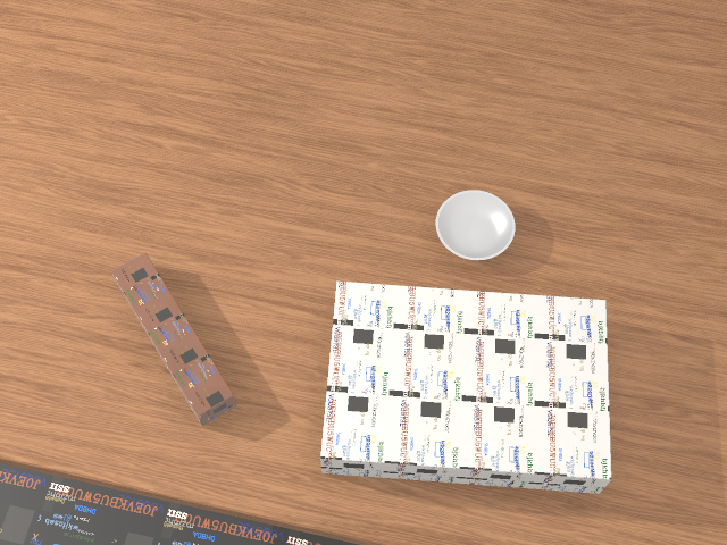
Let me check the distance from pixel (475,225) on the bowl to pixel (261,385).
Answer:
12.7 inches.
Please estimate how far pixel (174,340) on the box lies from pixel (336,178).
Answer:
11.5 inches.
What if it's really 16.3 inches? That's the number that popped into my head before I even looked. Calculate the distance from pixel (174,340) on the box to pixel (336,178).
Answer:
11.5 inches.
